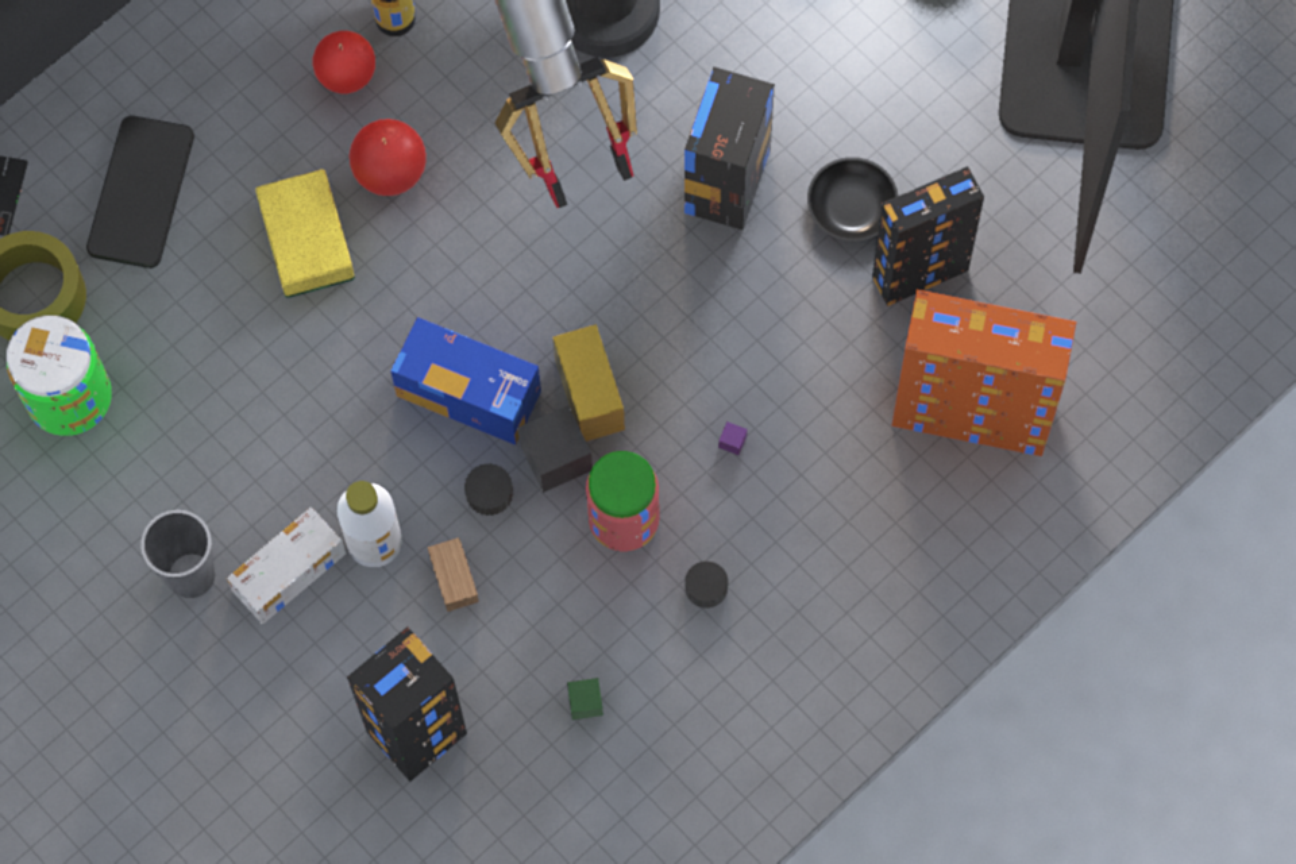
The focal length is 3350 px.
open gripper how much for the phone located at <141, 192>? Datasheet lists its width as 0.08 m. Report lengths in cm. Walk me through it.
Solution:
True size ≈ 8.0 cm (as stated)
So the width is 8.0 cm.
